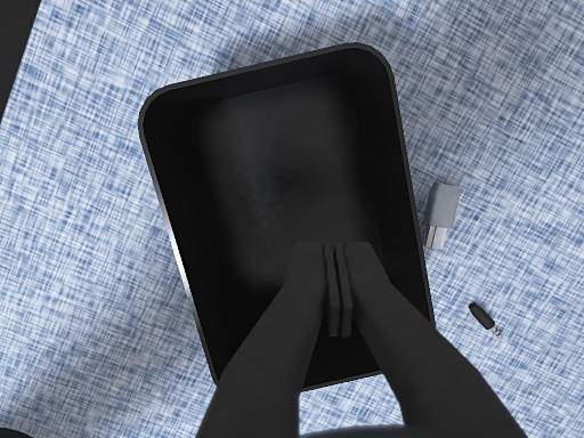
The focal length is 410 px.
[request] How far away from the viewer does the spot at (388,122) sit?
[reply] ~19.1cm
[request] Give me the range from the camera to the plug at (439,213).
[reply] ~26.1cm
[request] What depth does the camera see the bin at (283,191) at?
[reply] ~26.5cm
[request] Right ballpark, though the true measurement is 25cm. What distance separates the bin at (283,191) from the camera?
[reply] 25cm
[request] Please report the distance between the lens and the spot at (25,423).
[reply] ~27.8cm
